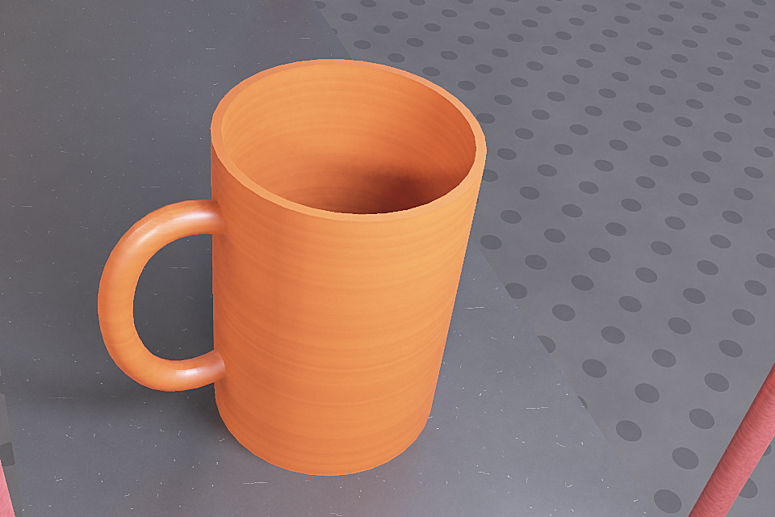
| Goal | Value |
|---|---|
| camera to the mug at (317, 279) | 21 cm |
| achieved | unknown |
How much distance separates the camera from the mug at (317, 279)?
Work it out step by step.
Actual size ≈ 9.7 cm
Edges: (135, 223), (455, 293)
Size in the image = √((455 − 135)² + (293 − 223)²) = 328 px
Focal length ≈ 980 px
Distance from the camera = focal length × actual size ÷ size in the image = 980 × 9.7 ÷ 328 = 29.0 cm
